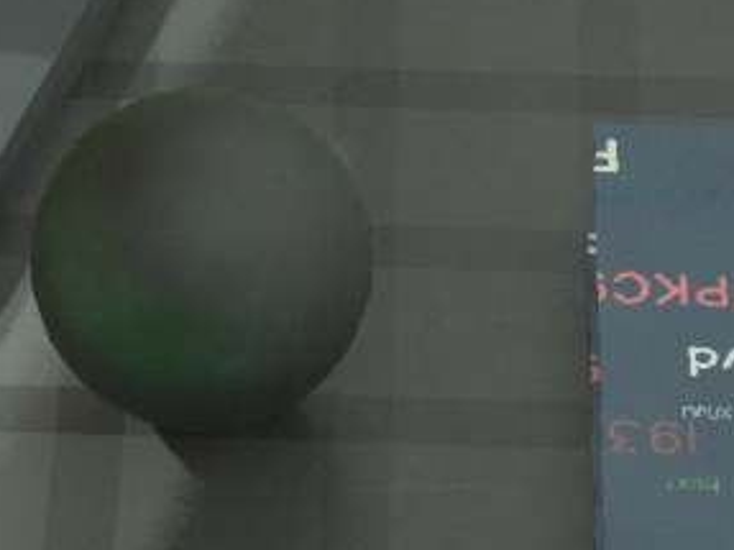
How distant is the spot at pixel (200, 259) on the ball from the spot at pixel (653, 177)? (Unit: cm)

About 10 centimeters

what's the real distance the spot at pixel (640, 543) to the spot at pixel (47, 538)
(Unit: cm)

About 10 centimeters

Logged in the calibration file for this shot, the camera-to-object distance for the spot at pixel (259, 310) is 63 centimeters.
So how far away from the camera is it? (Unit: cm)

63 centimeters

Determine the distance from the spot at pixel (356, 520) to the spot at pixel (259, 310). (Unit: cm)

About 4 centimeters

